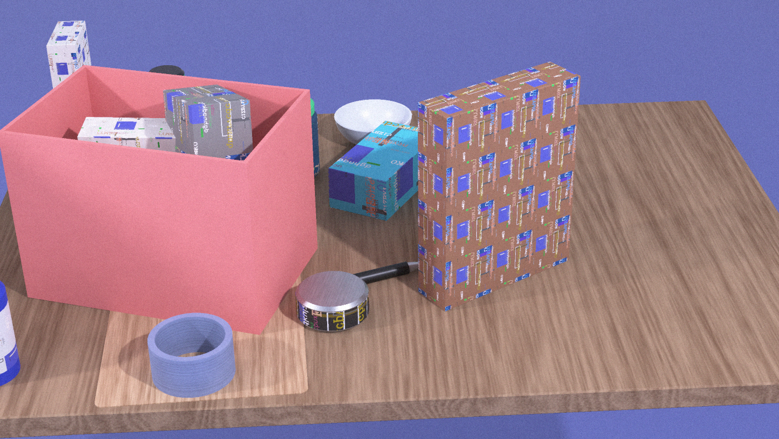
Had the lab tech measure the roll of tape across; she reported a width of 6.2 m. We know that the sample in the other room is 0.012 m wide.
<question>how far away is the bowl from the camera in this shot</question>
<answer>1.92 m</answer>
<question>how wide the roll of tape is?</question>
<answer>6.2 m can't be right. It looks like about 0.09 m.</answer>
